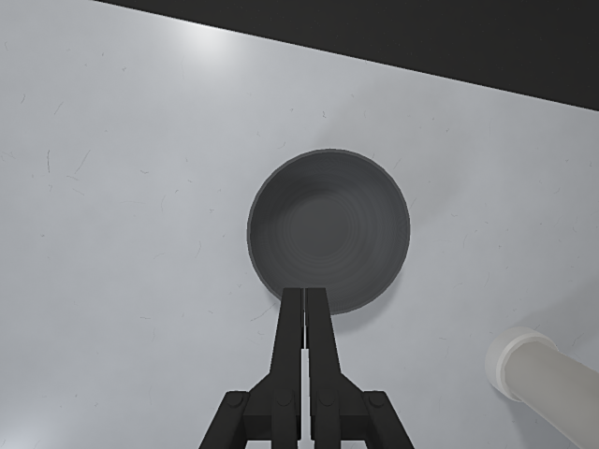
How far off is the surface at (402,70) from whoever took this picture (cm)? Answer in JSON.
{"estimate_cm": 29.9}

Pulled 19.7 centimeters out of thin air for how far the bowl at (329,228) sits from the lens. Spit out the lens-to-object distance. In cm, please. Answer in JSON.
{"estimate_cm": 30}

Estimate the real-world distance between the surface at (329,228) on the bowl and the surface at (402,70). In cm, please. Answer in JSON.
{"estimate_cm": 19.1}

